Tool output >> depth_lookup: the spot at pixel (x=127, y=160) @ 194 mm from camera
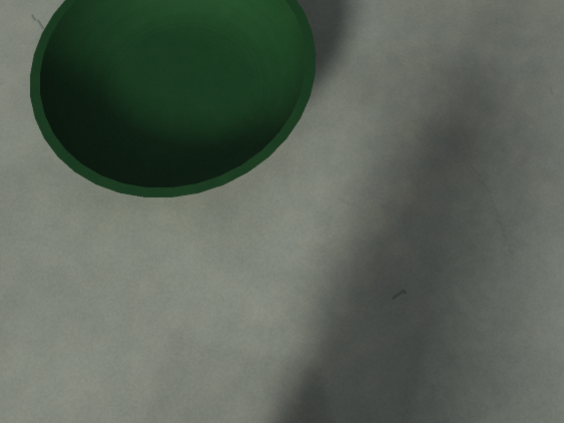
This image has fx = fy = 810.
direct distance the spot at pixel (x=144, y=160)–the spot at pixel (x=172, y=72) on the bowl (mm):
25
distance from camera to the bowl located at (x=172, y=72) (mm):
204
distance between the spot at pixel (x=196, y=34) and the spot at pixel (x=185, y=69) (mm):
10
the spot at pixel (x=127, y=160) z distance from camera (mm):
194
